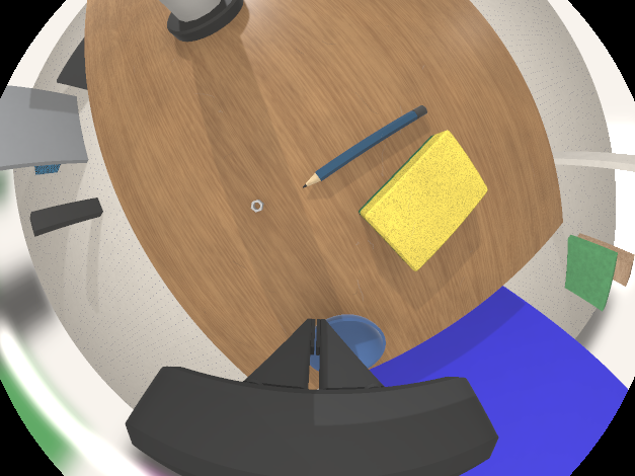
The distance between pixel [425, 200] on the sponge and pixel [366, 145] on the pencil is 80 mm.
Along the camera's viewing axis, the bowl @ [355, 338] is 265 mm out.
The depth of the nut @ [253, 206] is 222 mm.
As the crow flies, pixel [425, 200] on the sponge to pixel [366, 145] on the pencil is 80 mm.
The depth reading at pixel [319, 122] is 204 mm.
